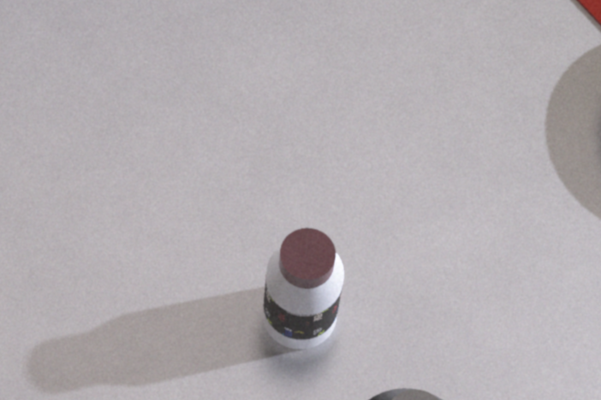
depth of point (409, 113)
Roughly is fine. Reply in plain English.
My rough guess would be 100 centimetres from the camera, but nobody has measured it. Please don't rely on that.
Seen from the camera, point (409, 113) lies at a depth of 132 centimetres.
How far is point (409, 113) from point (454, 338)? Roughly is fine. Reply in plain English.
Taking depth into account, point (409, 113) and point (454, 338) are 14 centimetres apart.
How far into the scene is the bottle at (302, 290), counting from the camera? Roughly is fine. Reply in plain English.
Measured from the camera, the bottle at (302, 290) is 119 centimetres away.
